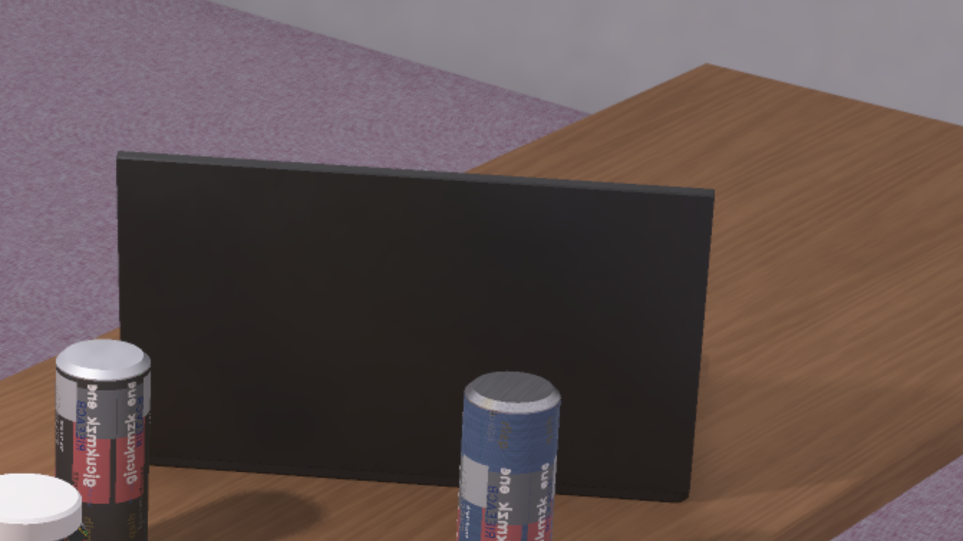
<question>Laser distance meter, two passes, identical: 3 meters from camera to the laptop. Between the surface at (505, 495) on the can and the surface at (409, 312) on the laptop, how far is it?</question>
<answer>Straight line: 0.23 meters.</answer>
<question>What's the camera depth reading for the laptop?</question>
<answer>3 meters, going by the figure you gave.</answer>
